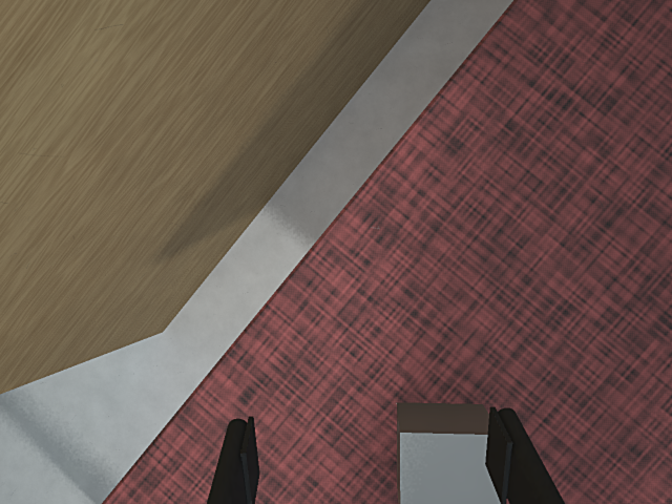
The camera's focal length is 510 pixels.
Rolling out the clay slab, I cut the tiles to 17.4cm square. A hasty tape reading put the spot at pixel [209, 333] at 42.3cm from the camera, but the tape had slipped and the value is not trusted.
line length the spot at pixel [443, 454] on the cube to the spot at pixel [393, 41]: 78.8cm
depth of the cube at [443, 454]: 21.6cm
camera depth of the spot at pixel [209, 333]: 92.1cm
